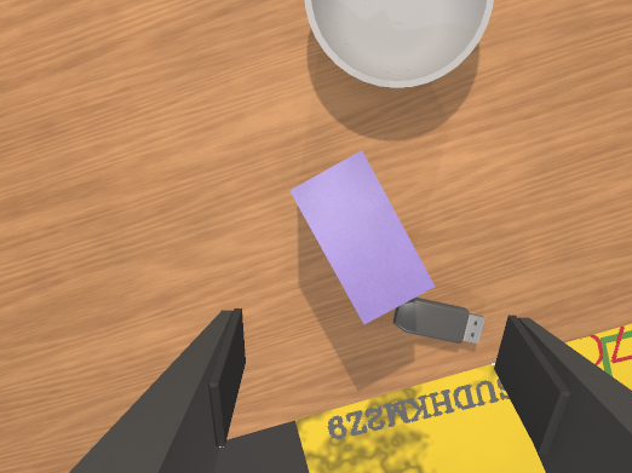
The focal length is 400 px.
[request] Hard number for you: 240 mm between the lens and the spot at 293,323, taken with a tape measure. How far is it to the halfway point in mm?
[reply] 120 mm.
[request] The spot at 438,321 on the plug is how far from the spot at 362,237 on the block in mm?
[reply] 84 mm.
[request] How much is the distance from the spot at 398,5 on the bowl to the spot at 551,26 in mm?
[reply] 87 mm.
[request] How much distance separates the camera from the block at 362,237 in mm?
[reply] 181 mm.
